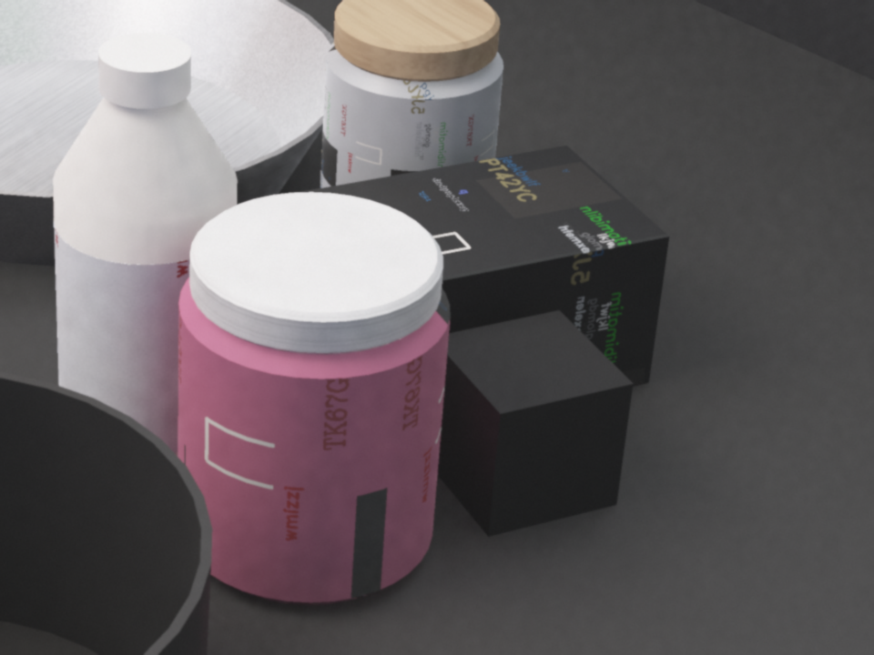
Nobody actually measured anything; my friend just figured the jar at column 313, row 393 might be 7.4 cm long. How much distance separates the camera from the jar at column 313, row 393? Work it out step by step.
Actual span ≈ 13.3 cm
Opposite edges: (314, 193), (314, 604)
Apparent span = 604 - 193 = 411 px
Focal length ≈ 2200 px
Depth = focal length * actual span / apparent span = 2200 * 13.3 / 411 = 71.2 cm
